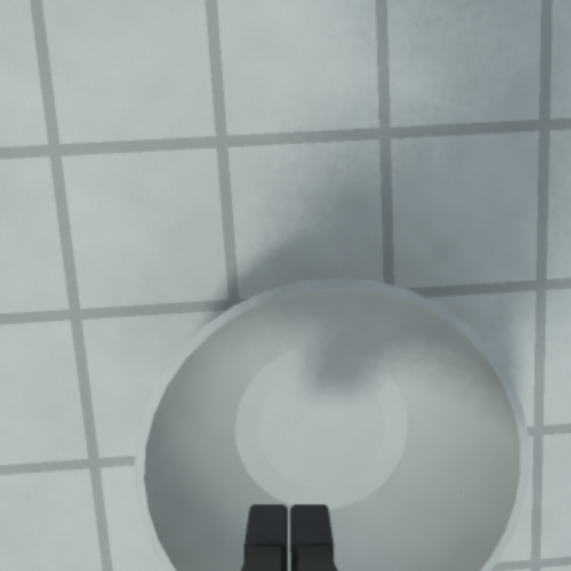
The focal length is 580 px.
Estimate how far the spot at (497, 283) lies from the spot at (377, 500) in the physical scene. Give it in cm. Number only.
9.6
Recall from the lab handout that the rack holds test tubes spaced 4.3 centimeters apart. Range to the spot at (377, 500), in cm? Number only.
22.1
